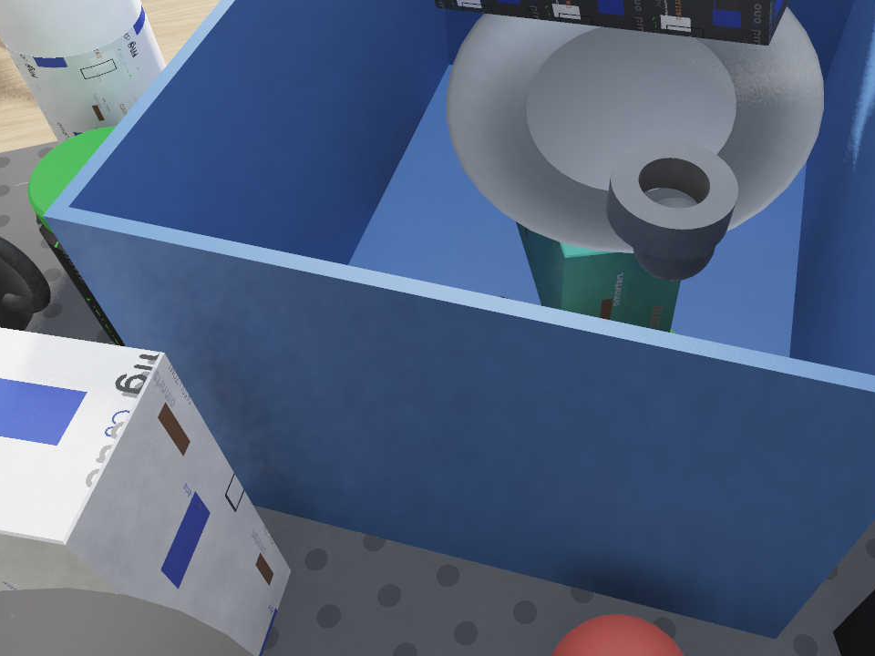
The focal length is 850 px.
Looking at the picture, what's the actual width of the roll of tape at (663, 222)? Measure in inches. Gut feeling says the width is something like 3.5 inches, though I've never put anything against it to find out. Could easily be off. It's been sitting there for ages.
2.2
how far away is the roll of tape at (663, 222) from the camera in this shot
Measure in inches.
14.3
